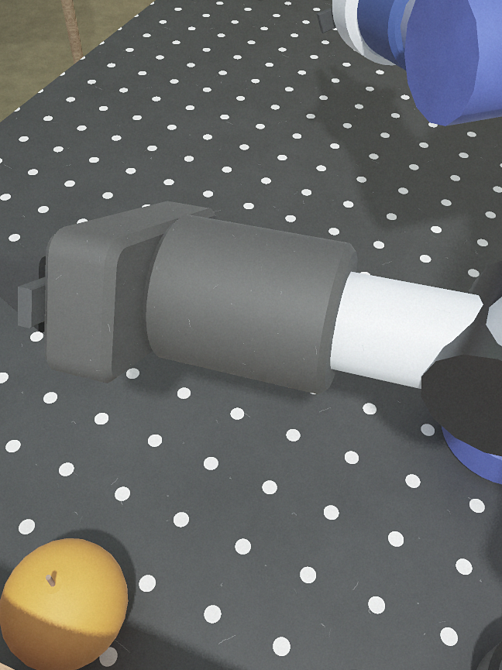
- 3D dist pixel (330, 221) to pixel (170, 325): 36 centimetres
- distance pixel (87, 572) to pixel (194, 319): 16 centimetres
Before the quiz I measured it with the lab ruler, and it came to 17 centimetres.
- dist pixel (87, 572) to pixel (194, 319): 17 centimetres
